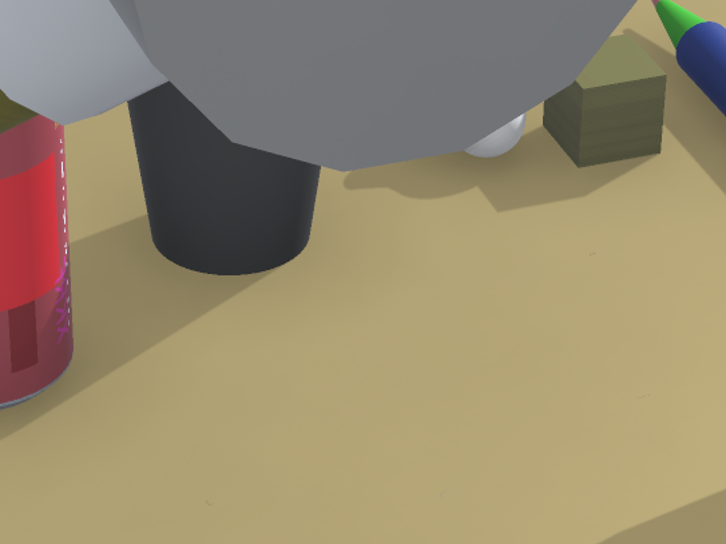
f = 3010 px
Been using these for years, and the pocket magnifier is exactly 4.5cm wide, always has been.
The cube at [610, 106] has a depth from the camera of 90.8cm.
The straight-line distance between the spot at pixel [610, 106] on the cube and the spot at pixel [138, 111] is 15.3cm.
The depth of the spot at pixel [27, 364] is 79.7cm.
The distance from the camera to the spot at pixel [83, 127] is 93.2cm.
